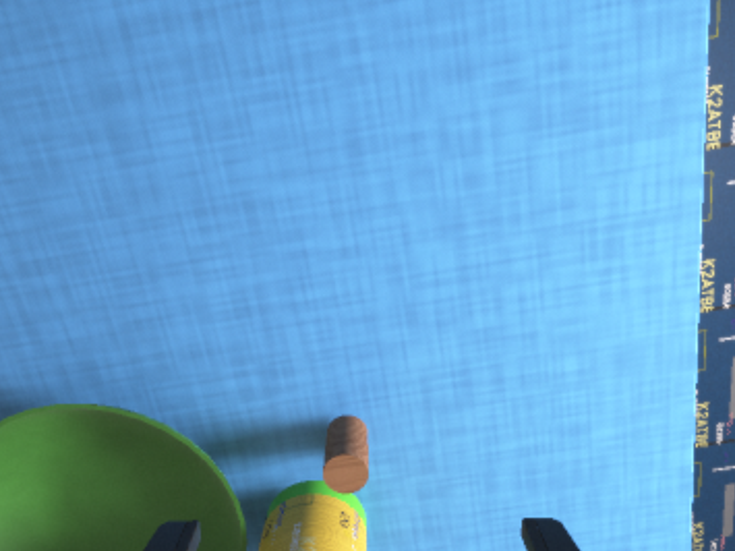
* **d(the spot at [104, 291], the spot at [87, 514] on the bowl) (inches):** 6.4
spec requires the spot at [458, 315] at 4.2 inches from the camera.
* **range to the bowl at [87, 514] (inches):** 14.7
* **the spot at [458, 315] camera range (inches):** 13.6
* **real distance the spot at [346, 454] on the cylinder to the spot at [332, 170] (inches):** 6.3
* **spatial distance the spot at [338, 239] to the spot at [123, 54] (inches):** 5.8
